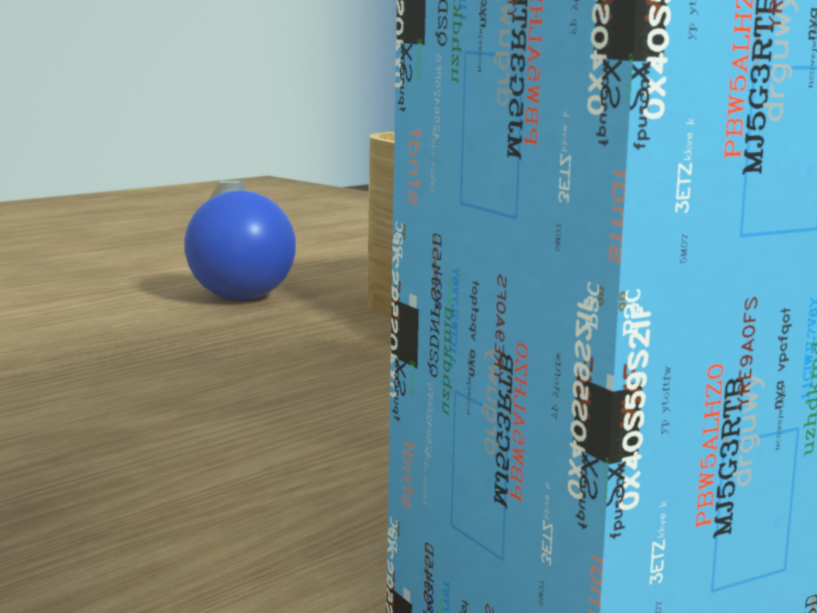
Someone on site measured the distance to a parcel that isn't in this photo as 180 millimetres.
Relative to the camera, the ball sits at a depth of 468 millimetres.
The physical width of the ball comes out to 41 millimetres.
